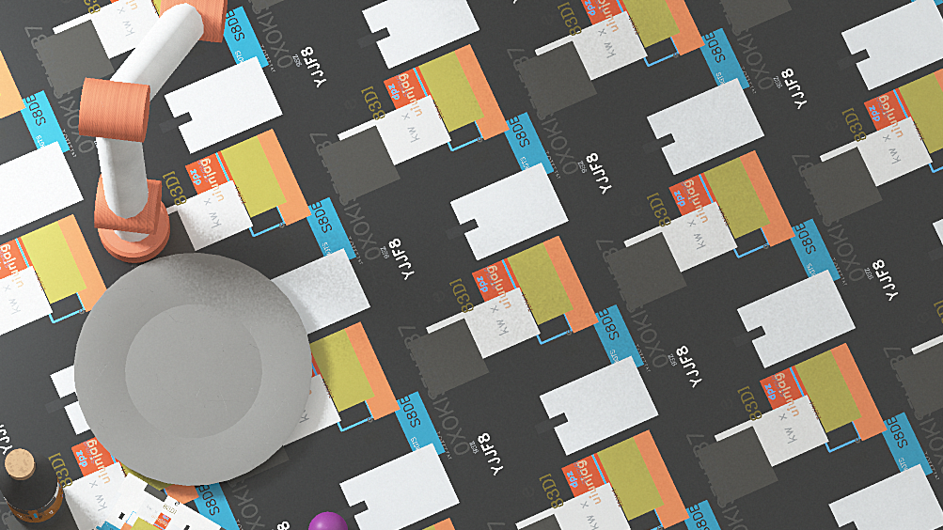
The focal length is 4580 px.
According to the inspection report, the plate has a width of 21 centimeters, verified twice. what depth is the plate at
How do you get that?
True size = 21.0 cm (your figure)
Endpoints: (74, 369), (311, 369)
Size in the image = 311 − 74 = 237 px
Depth = focal length × true size / size in the image = 4580 × 21.0 / 237 = 405.8 cm
